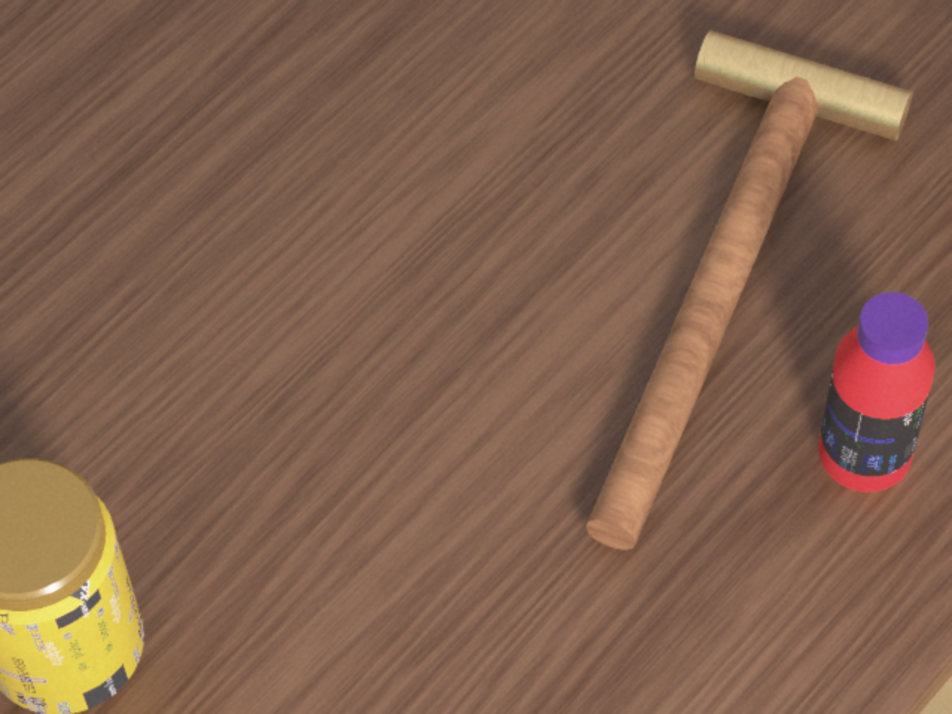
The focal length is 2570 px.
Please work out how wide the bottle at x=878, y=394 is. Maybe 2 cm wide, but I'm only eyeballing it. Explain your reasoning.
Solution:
Distance from the camera ≈ 117.2 cm
Endpoints: (830, 382), (926, 401)
Span in the image = √((926 - 830)² + (401 - 382)²) = 98 px
Actual span = distance from the camera · span in the image / focal length = 117.2 · 98 / 2570 = 4.5 cm
